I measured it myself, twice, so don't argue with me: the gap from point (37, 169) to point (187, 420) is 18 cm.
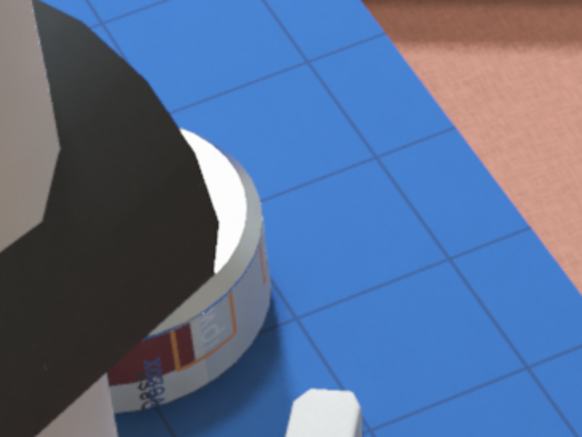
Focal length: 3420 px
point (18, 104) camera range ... 56 cm
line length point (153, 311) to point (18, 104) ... 6 cm
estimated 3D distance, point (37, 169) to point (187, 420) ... 18 cm
